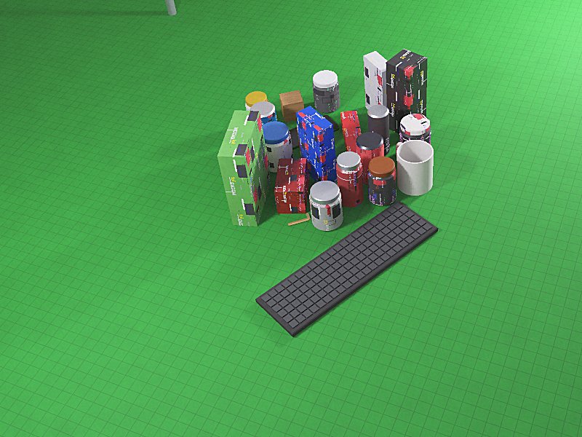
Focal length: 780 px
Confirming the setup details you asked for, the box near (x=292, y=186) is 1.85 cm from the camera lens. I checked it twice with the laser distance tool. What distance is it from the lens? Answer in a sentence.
Roughly 1.85 m. The 1.85 cm figure must have the wrong number or unit.
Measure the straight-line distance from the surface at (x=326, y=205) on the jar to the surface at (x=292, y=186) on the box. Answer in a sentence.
My estimate is 0.12 m.
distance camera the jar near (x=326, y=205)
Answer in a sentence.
I'd estimate 1.78 m.
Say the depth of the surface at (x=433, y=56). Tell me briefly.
Around 2.29 m.
